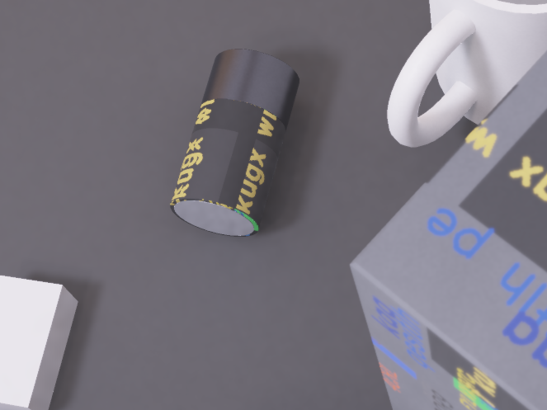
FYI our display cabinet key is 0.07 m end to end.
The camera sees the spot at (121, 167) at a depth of 0.48 m.
